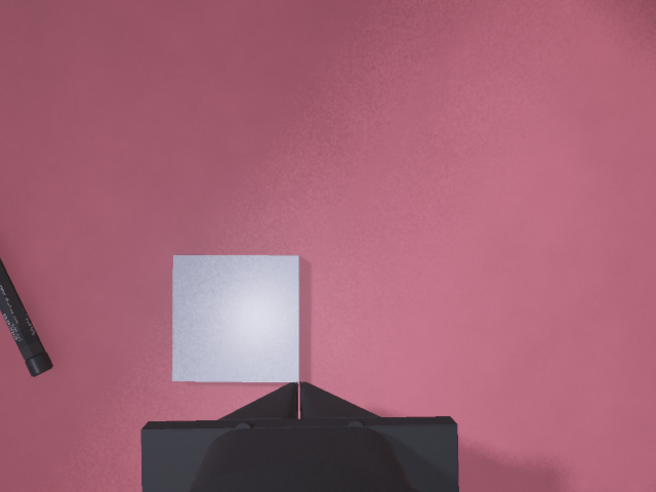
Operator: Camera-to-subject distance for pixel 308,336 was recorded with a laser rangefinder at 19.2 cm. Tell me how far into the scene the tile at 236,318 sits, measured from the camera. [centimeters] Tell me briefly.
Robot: In camera coordinates, the tile at 236,318 has a depth of 18.2 cm.
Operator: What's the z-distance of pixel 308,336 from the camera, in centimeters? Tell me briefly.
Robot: In camera coordinates, pixel 308,336 has a depth of 19.2 cm.
